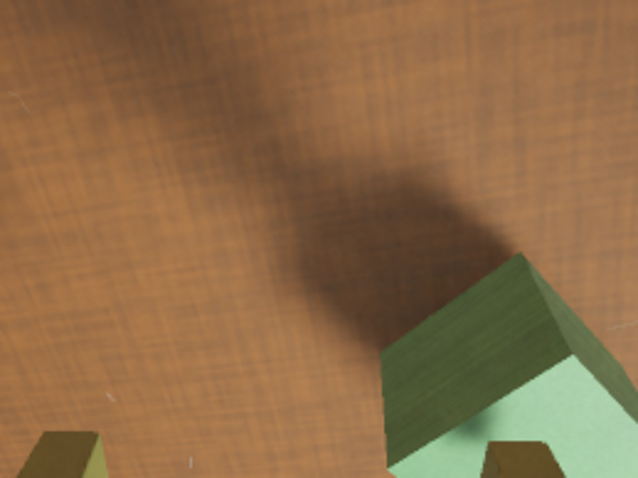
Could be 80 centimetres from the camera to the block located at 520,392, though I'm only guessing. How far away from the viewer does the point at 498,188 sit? 14.1 centimetres.
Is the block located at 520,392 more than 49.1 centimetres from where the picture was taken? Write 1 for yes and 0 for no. 0
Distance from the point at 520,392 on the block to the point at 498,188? 4.6 centimetres.
